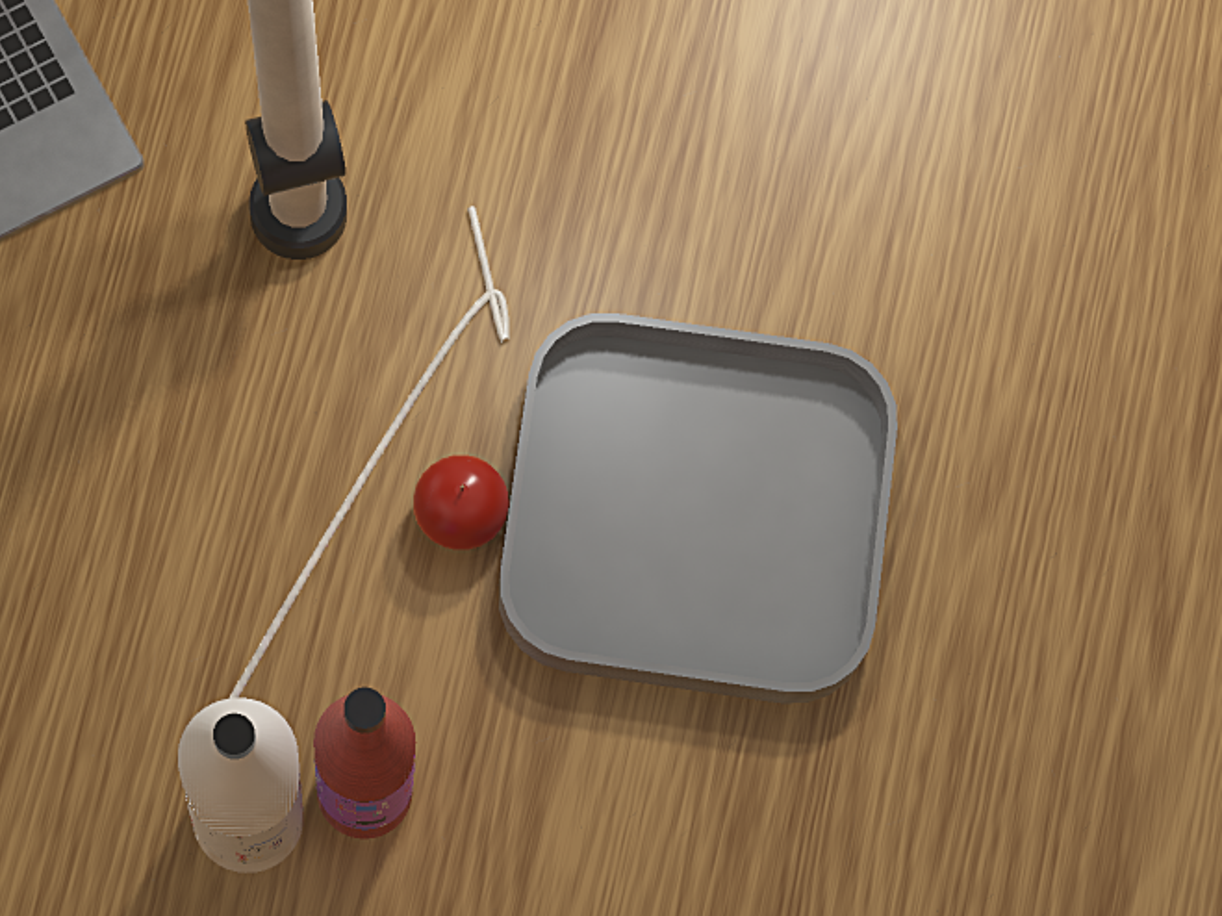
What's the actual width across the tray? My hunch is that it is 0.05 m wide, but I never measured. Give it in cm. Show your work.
Depth ≈ 282.0 cm
Opposite edges: (515, 481), (883, 534)
Span in the image = sqrt((883 - 515)^2 + (534 - 481)^2) = 372 px
Focal length ≈ 3480 px
Physical span = depth * span in the image / focal length = 282.0 * 372 / 3480 = 30.1 cm
